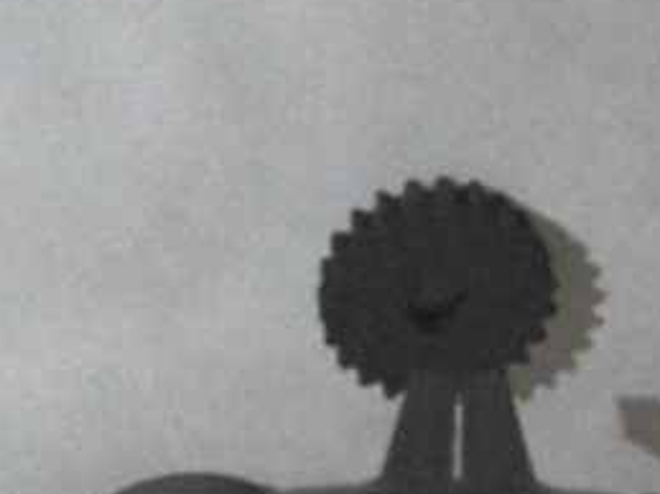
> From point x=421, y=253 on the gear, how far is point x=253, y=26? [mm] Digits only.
51
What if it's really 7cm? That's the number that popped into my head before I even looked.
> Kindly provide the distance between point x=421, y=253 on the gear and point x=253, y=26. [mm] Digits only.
51
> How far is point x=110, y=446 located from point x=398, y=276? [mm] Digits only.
76
